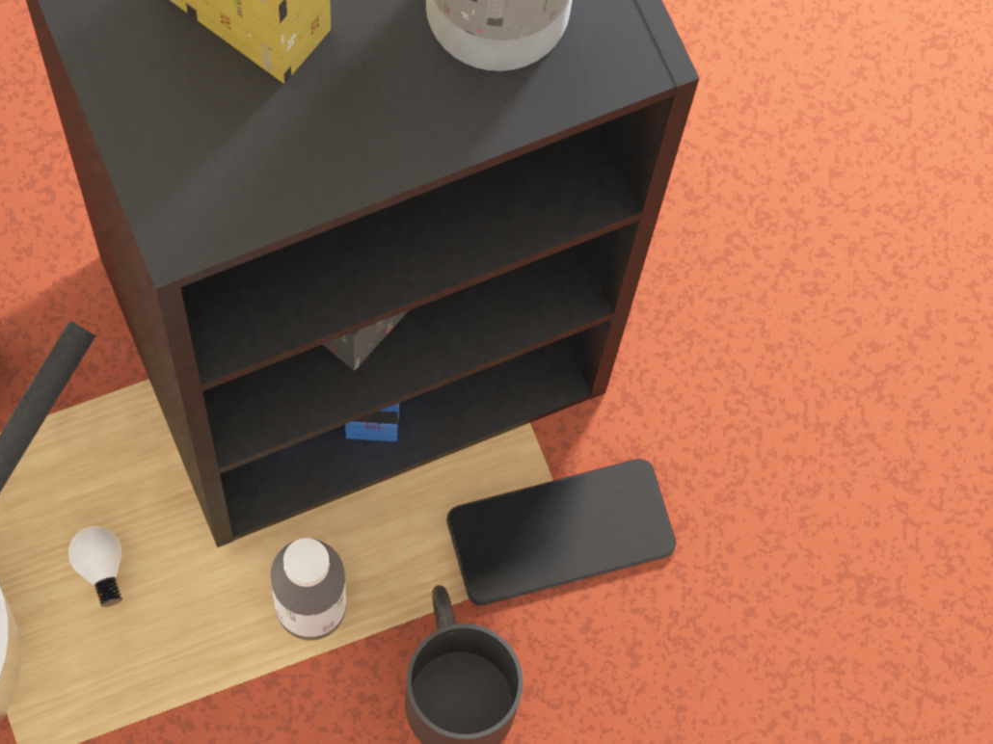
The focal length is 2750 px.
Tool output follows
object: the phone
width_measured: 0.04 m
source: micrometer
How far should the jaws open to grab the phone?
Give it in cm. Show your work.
True span ≈ 4.0 cm, as given
Answer: 4.0 cm
